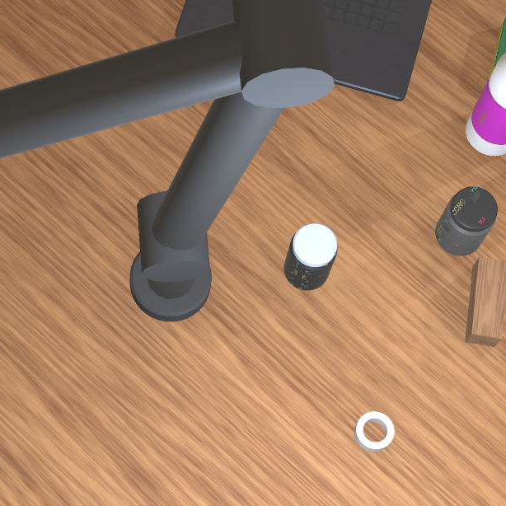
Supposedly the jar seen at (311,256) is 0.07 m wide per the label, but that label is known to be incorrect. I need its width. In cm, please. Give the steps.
Distance ≈ 189.6 cm
Edges: (289, 249), (332, 264)
Span in pixels = √((332 − 289)² + (264 − 249)²) = 46 px
Focal length ≈ 1450 px
Actual span = distance × span in pixels / focal length = 189.6 × 46 / 1450 = 6.0 cm
